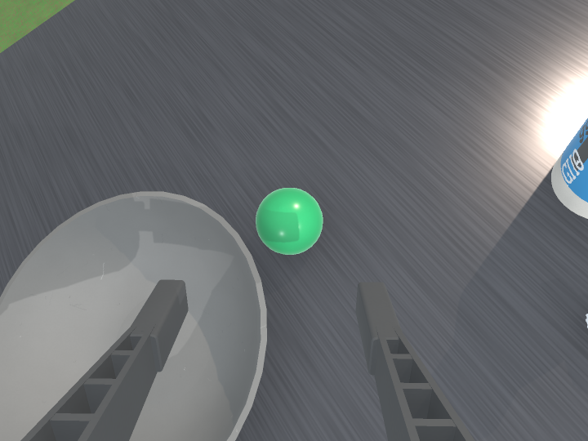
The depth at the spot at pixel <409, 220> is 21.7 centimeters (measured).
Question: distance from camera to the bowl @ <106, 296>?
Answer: About 23.3 centimeters.

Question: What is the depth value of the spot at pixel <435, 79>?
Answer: About 24.7 centimeters.

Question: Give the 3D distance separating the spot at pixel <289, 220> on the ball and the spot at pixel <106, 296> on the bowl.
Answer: About 12.2 centimeters.

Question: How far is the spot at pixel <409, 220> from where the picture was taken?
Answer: 21.7 centimeters.

